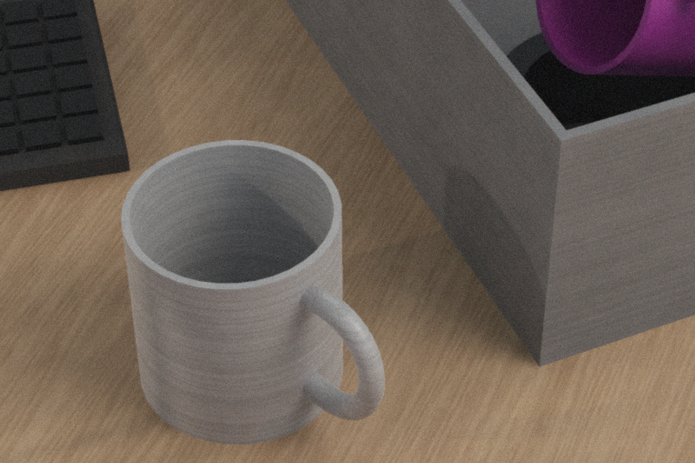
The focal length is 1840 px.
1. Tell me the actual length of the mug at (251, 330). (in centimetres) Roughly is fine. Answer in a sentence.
It comes to about 12 centimeters.
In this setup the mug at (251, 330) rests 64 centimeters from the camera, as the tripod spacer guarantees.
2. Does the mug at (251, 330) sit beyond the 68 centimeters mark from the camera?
No.
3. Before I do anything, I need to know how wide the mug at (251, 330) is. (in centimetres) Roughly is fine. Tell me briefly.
8 centimeters wide.
